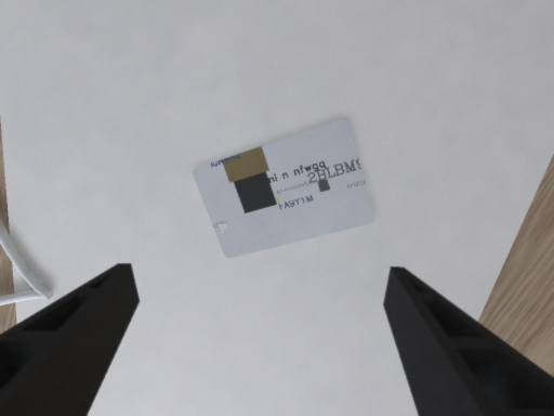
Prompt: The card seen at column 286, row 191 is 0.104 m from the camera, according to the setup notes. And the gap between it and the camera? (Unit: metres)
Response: 0.104 m

